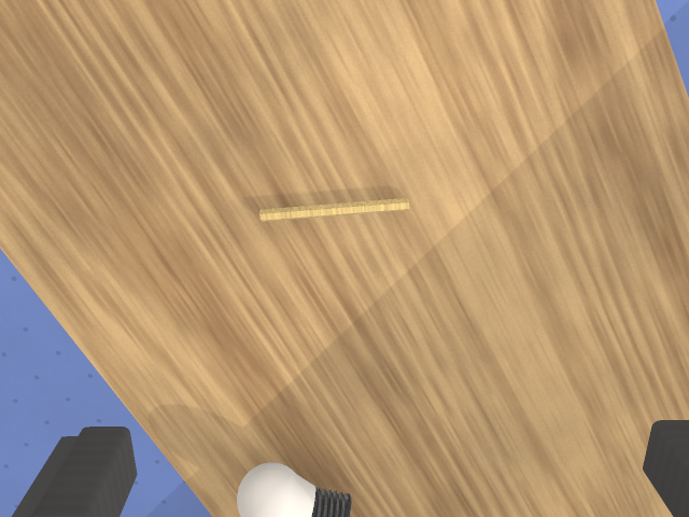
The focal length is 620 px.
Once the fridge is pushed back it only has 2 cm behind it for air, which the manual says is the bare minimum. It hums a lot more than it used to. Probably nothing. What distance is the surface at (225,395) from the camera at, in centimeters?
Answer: Approximately 28.4 cm
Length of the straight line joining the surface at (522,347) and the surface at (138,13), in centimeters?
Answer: Approximately 20.7 cm
